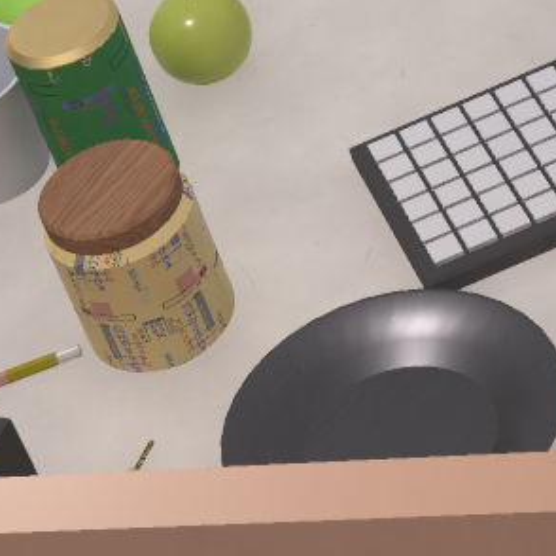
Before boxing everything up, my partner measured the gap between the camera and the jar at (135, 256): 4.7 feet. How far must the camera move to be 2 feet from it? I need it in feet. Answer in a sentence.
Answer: Going by the figure you gave, it's 2.7 feet.
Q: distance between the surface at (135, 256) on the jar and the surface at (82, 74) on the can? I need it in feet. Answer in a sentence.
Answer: I get 0.4 feet.
